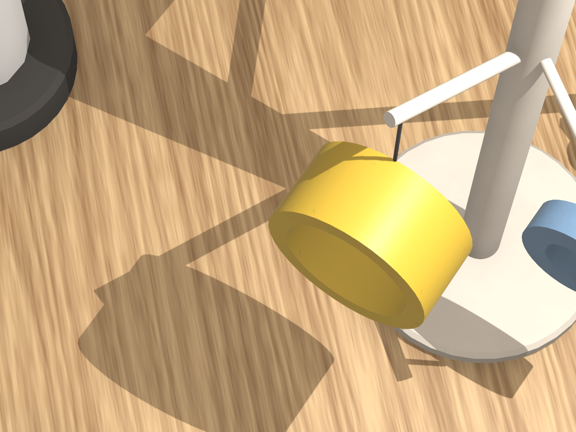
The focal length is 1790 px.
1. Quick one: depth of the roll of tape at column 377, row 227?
35.3 inches
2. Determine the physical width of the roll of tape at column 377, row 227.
3.8 inches
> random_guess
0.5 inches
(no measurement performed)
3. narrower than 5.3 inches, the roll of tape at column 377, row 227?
yes
